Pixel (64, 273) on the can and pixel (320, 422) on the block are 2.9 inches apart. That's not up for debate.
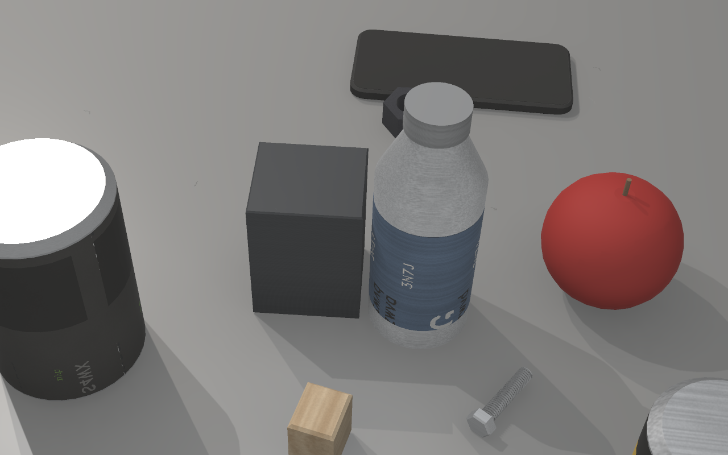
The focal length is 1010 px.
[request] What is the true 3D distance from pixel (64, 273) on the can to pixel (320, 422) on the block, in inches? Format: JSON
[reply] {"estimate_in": 2.9}
